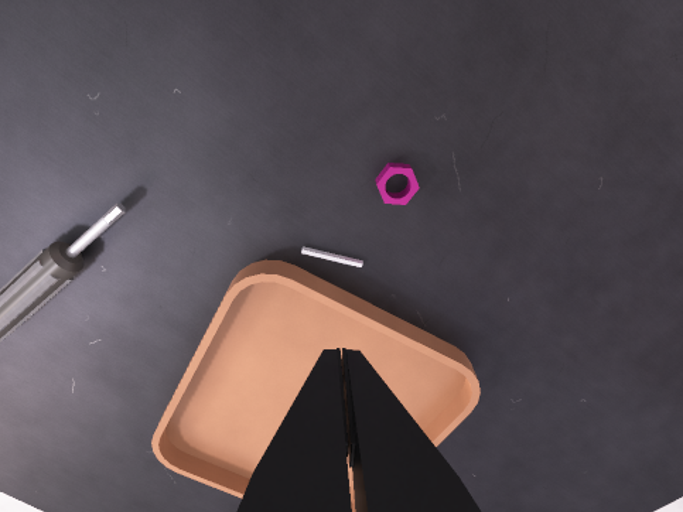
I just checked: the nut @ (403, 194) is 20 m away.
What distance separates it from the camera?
20 m can't be right. It looks like about 20 centimetres.
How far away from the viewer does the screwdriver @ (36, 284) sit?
20.1 centimetres.
